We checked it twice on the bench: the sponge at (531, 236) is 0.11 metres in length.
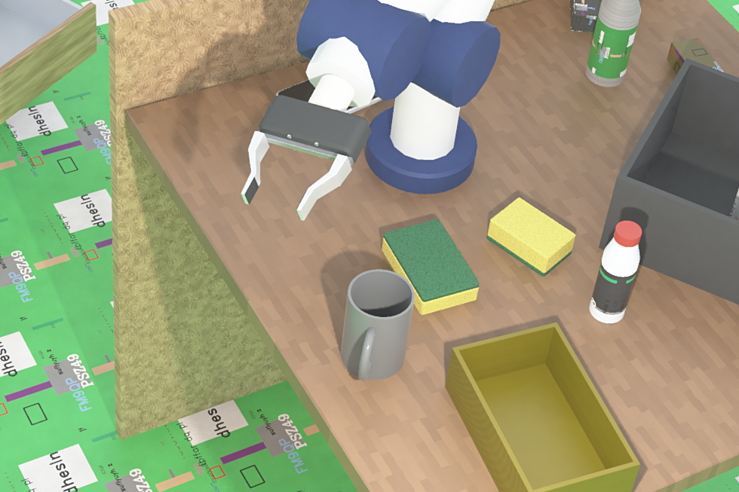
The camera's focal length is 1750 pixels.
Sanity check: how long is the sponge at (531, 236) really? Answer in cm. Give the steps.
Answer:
Actual size ~ 11.0 cm (as stated)
Answer: 11.0 cm
